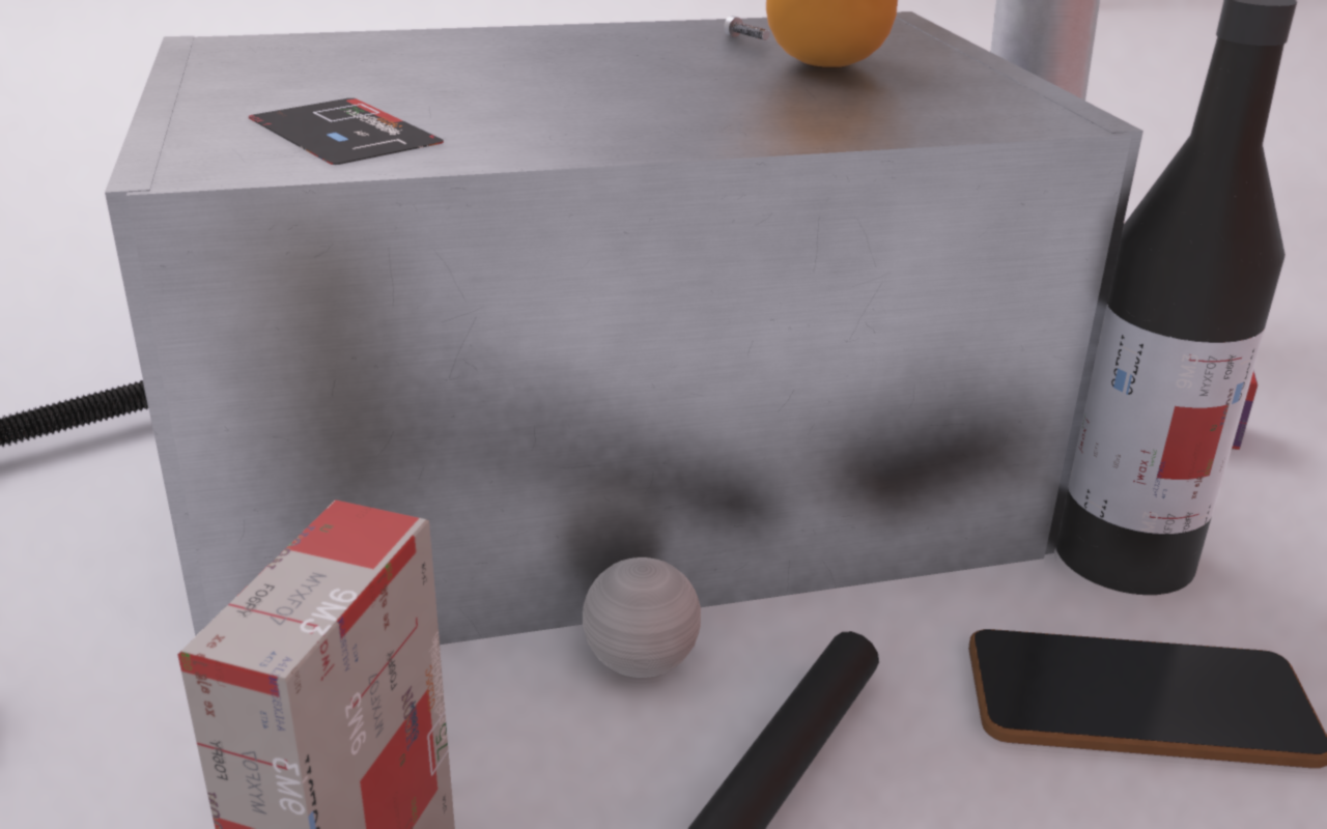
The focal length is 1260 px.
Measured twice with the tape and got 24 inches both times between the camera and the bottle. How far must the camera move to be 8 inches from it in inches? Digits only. 16
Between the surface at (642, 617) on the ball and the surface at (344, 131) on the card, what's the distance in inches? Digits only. 10.2
